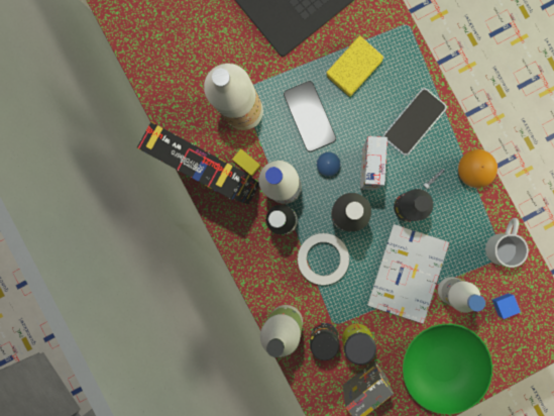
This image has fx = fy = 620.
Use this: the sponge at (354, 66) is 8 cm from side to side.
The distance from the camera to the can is 141 cm.
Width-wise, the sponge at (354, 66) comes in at 8 cm.
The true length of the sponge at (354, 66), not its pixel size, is 13 cm.
